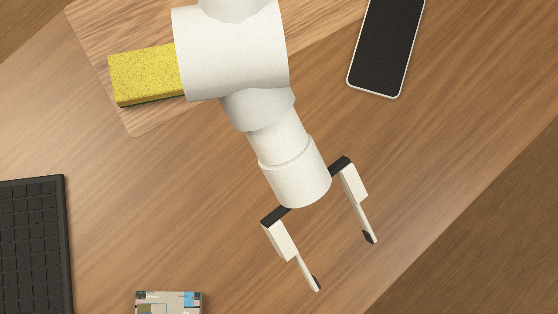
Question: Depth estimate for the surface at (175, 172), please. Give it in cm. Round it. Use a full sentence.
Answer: The depth of the surface at (175, 172) is 101 centimetres.

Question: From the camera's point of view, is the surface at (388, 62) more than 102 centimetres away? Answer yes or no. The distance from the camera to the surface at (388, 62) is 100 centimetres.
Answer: no

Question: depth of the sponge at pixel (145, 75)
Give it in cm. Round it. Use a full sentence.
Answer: The sponge at pixel (145, 75) sits 97 centimetres from the camera.

